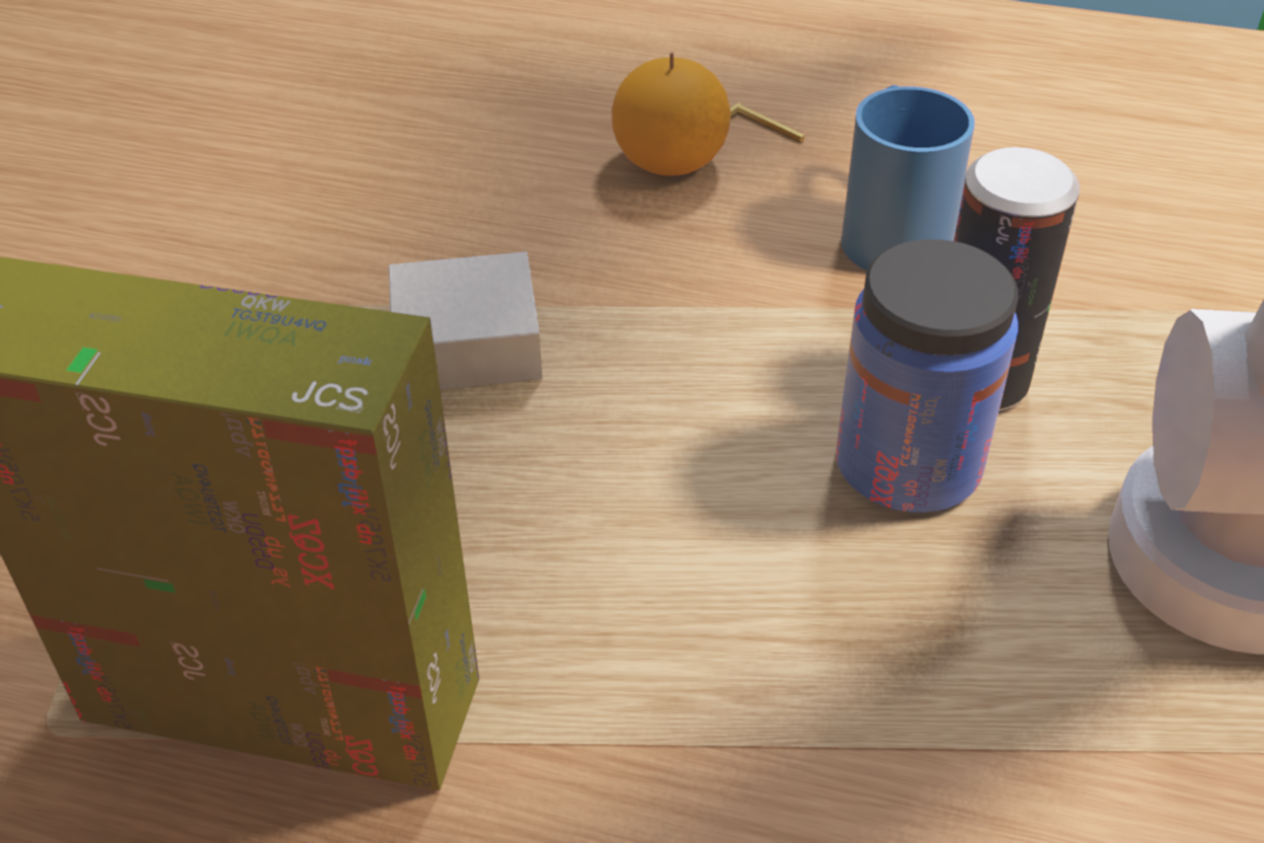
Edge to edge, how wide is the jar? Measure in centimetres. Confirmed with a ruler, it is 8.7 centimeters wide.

8.7

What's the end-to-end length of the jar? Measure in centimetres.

15.9

